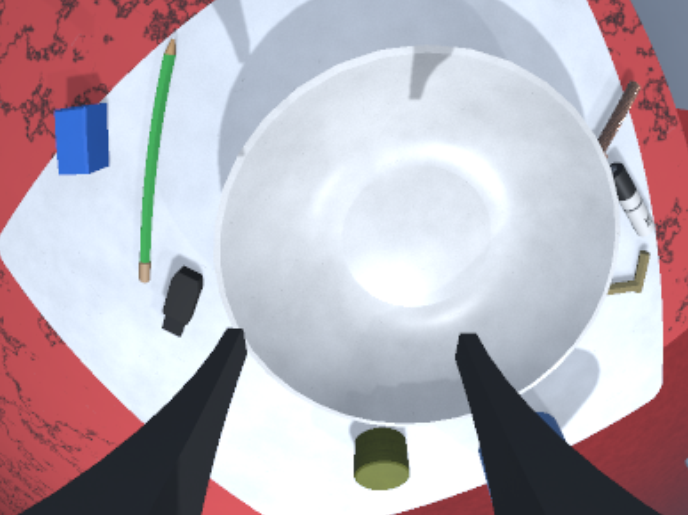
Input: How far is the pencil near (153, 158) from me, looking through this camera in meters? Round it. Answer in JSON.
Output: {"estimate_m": 0.18}
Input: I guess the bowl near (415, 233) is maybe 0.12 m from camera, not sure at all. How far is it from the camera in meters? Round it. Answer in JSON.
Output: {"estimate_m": 0.2}
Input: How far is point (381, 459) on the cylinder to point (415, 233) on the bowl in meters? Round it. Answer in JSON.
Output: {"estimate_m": 0.16}
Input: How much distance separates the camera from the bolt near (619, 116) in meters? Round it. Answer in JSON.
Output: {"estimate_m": 0.16}
